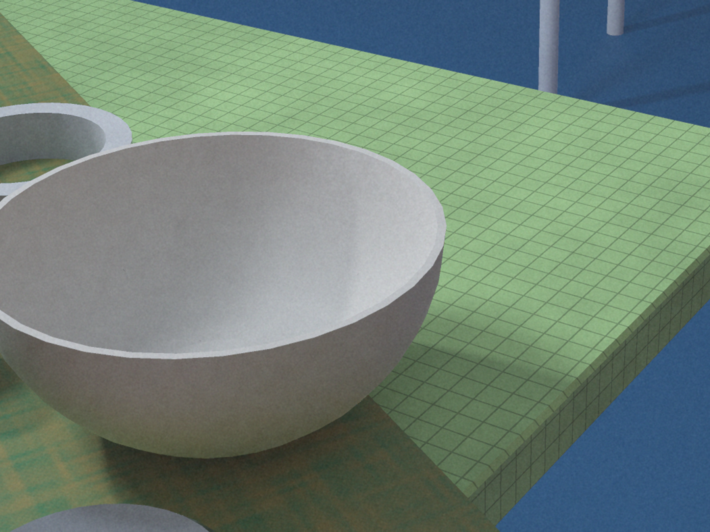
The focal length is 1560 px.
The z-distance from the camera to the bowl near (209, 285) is 61 cm.
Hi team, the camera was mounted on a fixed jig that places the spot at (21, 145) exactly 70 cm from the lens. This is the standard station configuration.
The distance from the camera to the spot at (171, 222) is 57 cm.
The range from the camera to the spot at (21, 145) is 70 cm.
